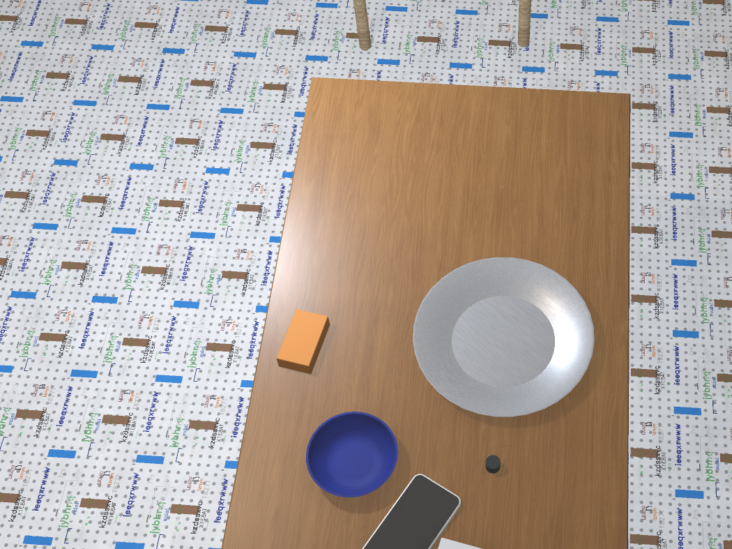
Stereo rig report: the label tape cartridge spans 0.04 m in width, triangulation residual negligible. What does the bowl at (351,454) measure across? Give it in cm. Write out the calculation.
Distance from the camera ≈ 152.2 cm
Endpoints: (306, 454), (397, 454)
Size in the image = 397 − 306 = 91 px
Focal length ≈ 1160 px
Physical size = distance from the camera × size in the image / focal length = 152.2 × 91 / 1160 = 11.9 cm
